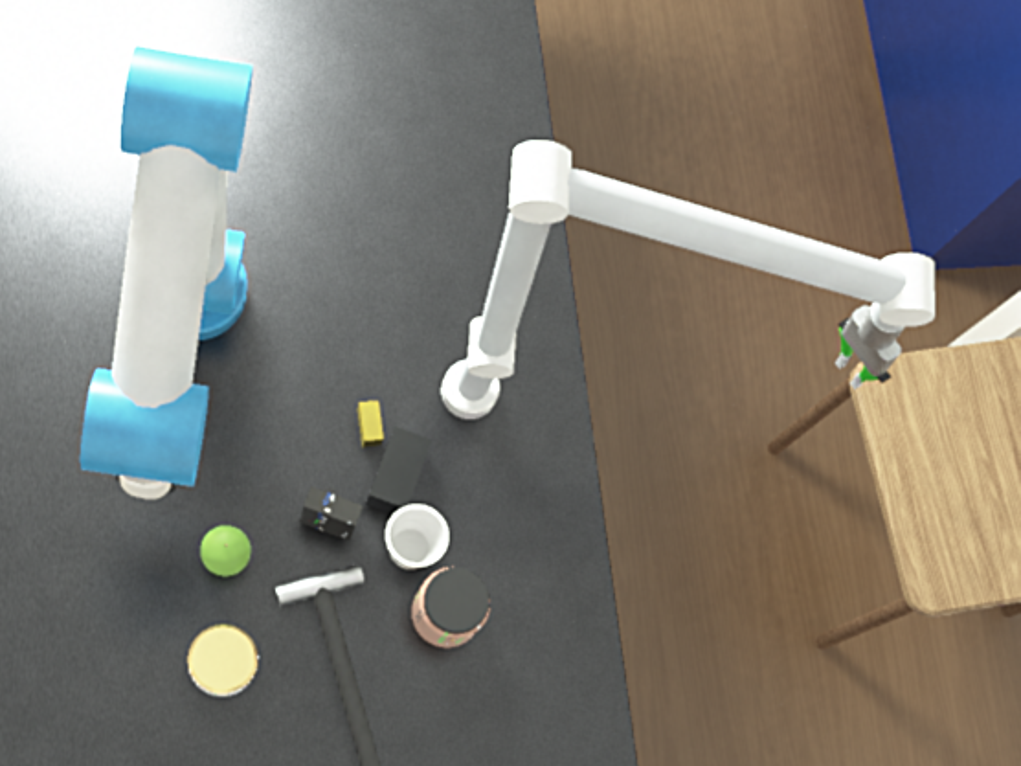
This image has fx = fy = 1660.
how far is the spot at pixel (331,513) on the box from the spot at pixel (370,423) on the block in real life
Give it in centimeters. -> 16 centimeters
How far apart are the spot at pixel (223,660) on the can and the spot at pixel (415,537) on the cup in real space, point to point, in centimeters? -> 30 centimeters
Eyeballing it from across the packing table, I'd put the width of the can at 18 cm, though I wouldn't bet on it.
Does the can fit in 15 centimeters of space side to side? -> Yes
